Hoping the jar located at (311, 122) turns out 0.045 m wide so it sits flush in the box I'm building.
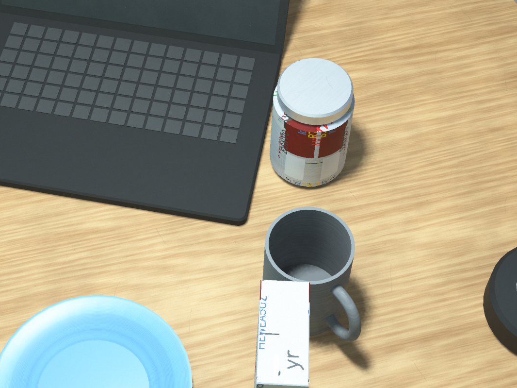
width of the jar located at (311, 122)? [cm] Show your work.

Depth ~ 100.4 cm
Edges: (271, 119), (350, 125)
Size in the image = sqrt((350 - 271)**2 + (125 - 119)**2) = 79 px
Focal length ~ 1090 px
Physical size = depth * size in the image / focal length = 100.4 * 79 / 1090 = 7.3 cm
